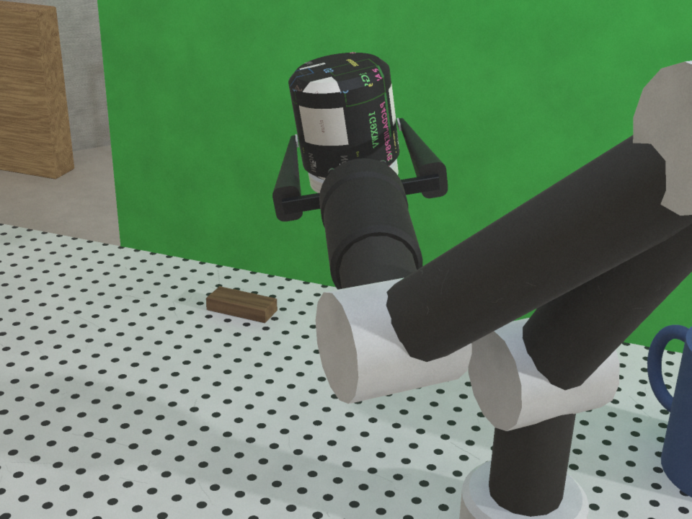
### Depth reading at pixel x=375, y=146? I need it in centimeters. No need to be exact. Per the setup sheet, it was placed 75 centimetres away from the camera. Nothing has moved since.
75

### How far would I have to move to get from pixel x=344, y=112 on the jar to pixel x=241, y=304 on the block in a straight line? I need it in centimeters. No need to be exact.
21

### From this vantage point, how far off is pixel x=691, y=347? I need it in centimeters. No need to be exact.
62

